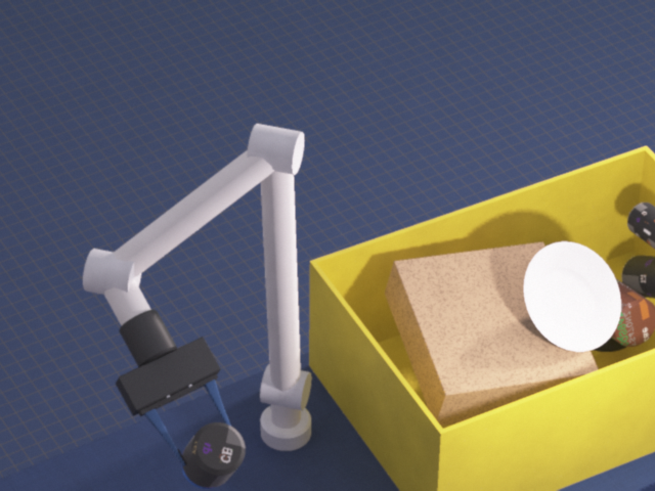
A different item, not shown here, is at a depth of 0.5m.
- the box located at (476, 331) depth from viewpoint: 3.65m.
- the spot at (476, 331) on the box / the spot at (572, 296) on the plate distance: 0.16m.
